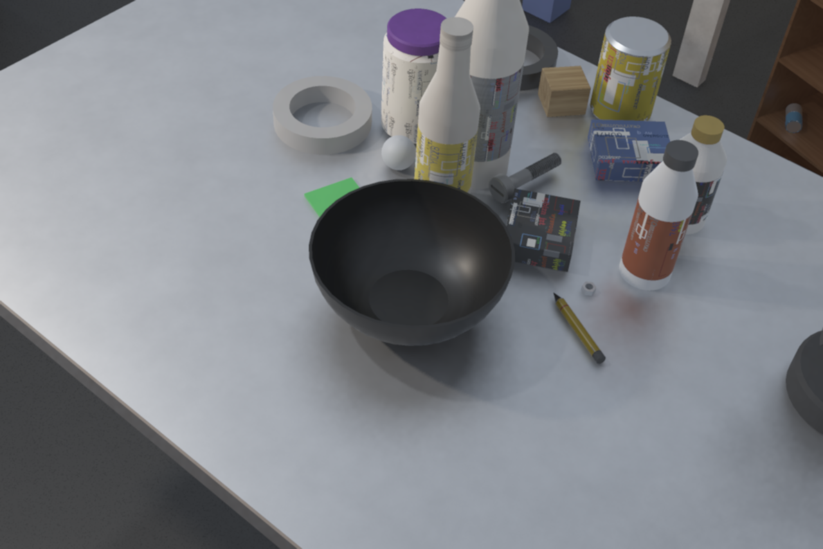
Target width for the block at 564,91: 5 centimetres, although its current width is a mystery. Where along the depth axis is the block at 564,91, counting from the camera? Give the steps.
True size ≈ 6.3 cm
Endpoints: (538, 93), (590, 89)
Size in the image = √((590 - 538)² + (93 - 89)²) = 52 px
Focal length ≈ 1050 px
Distance = focal length · true size / size in the image = 1050 · 6.3 / 52 = 127.2 cm
